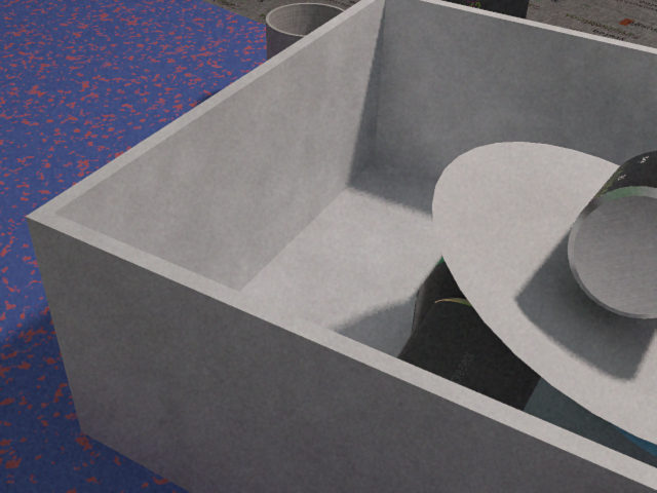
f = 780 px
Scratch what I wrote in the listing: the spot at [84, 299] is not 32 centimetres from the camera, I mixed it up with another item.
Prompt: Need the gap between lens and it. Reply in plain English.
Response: Relative to the camera, the spot at [84, 299] sits at a depth of 41.2 centimetres.

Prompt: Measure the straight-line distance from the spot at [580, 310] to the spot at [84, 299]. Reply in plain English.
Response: The spot at [580, 310] and the spot at [84, 299] are 27.9 centimetres apart.

